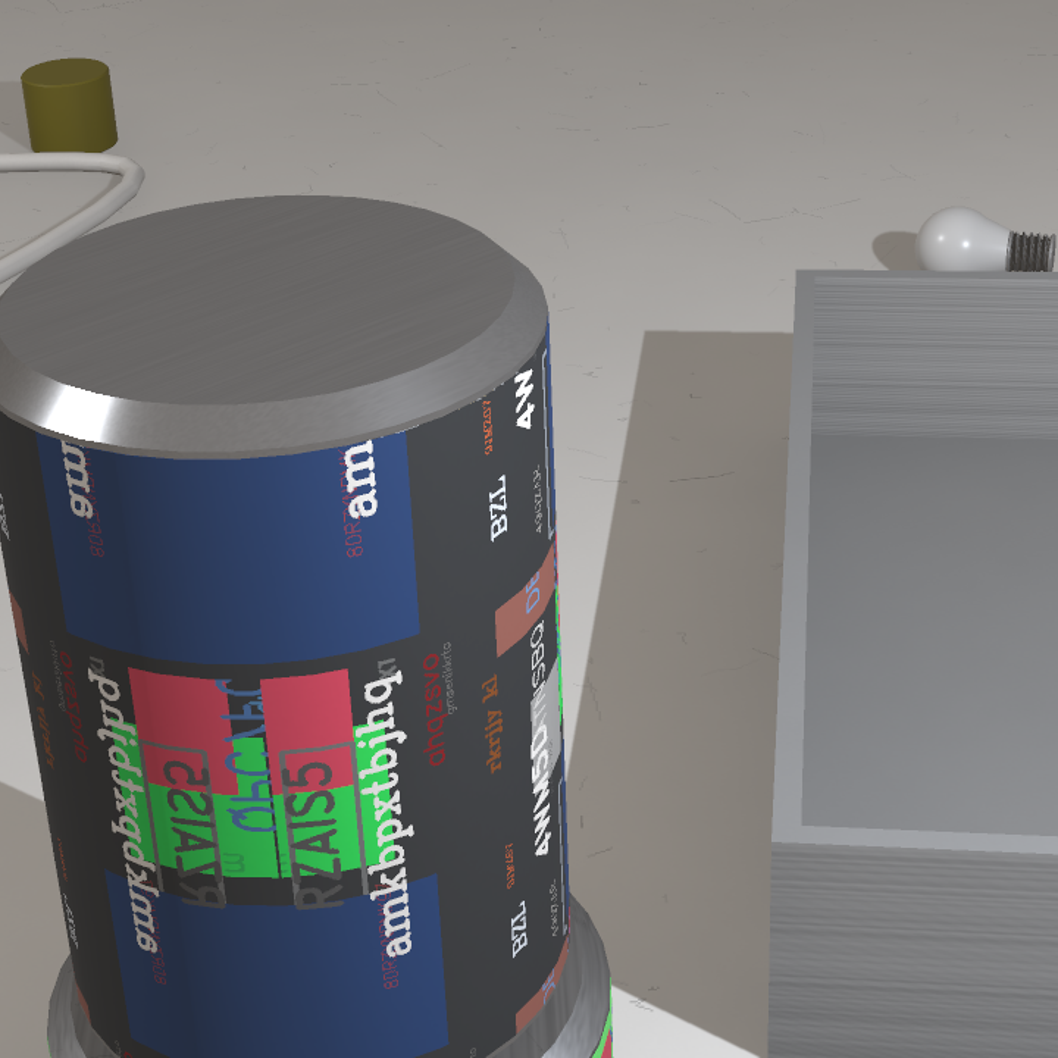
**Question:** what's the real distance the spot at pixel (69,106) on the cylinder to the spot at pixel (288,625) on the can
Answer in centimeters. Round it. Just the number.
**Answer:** 51

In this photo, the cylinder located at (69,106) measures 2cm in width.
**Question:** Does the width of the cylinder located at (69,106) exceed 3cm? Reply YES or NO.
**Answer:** NO

